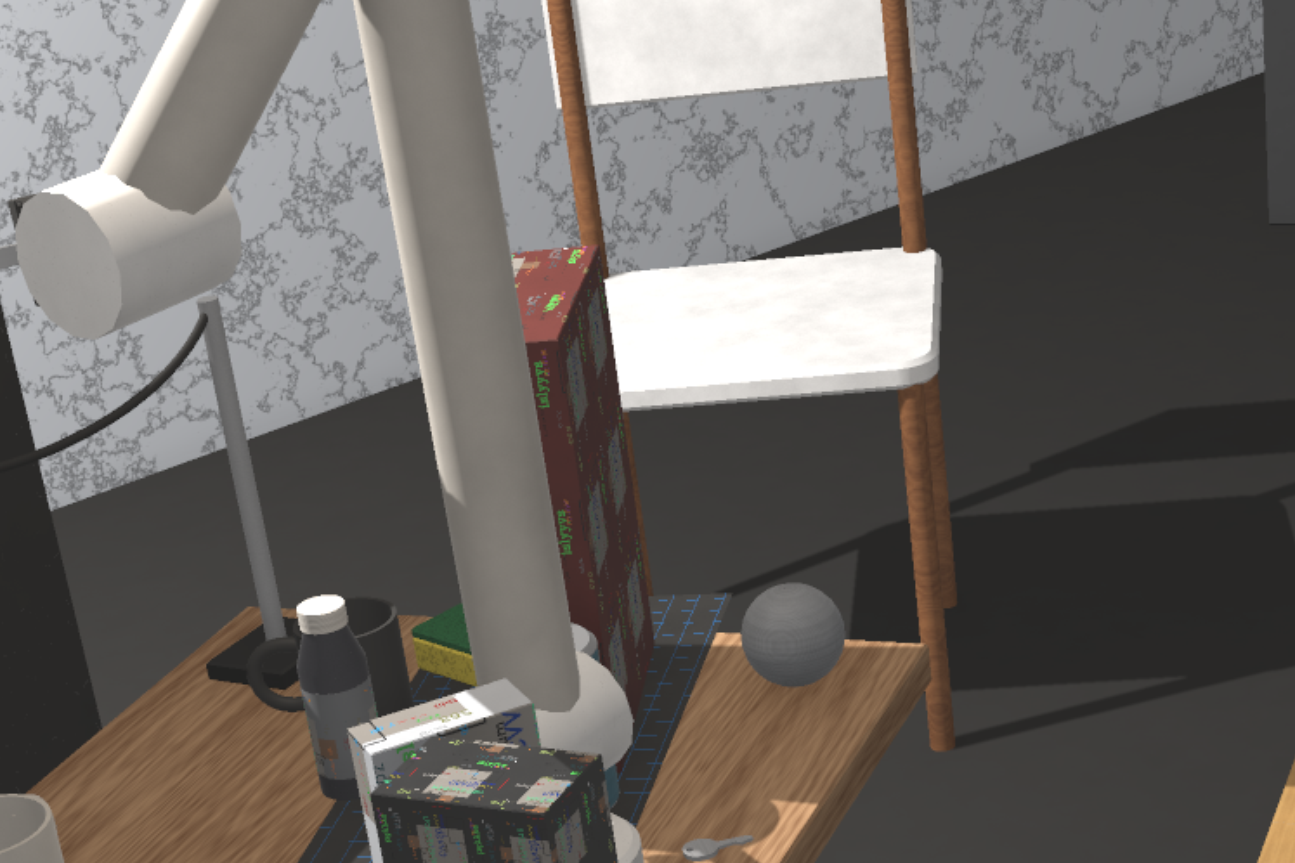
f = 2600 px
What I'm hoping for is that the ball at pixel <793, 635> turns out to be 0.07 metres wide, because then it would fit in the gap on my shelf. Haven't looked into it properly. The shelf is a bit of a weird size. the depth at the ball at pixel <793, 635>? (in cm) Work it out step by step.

Actual span ≈ 6.6 cm
Edges: (741, 634), (843, 634)
Span in pixels = 843 − 741 = 102 px
Depth = focal length × actual span / span in pixels = 2600 × 6.6 / 102 = 168.2 cm
